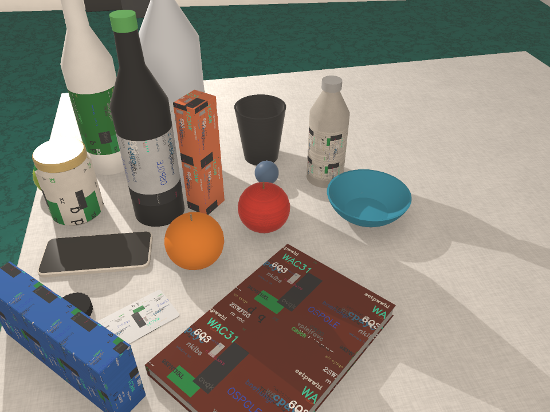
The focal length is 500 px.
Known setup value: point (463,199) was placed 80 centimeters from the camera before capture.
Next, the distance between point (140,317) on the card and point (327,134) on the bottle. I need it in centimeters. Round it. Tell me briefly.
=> Straight line: 37 centimeters.
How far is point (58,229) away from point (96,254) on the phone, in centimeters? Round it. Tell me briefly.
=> It comes to 10 centimeters.
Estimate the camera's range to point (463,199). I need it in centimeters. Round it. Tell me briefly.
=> The answer is 80 centimeters.
